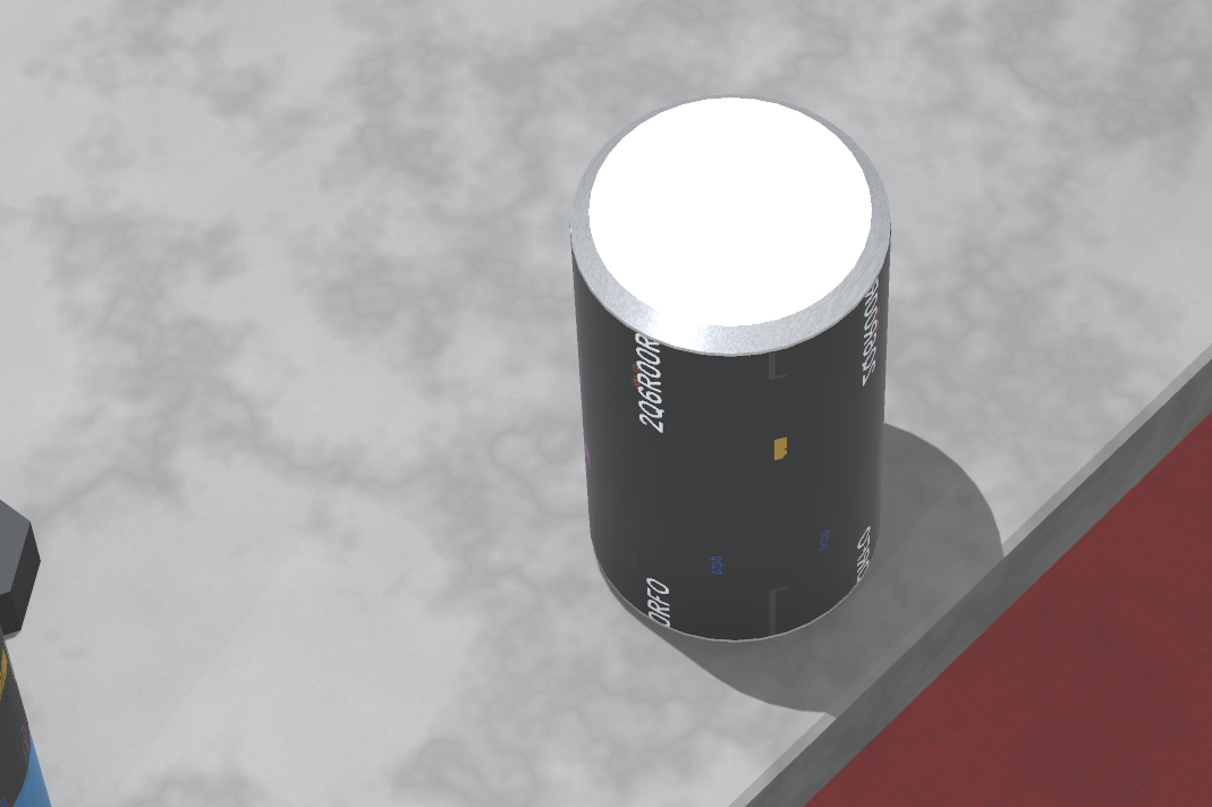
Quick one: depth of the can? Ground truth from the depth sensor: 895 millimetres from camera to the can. 895 millimetres, as you mentioned.
